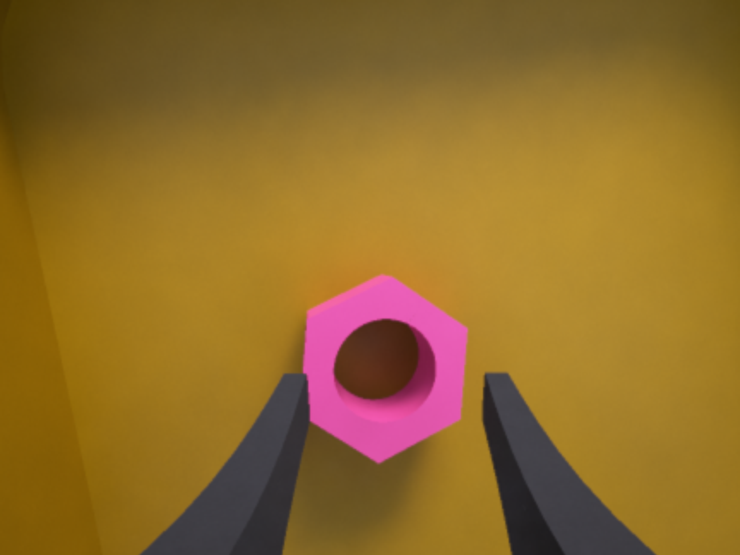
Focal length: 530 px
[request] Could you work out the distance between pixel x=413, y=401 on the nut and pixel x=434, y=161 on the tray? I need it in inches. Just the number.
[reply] 2.6
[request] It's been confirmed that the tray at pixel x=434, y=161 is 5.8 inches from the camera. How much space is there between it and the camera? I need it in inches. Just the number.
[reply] 5.8
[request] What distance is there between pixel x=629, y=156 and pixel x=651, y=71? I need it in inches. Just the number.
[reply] 1
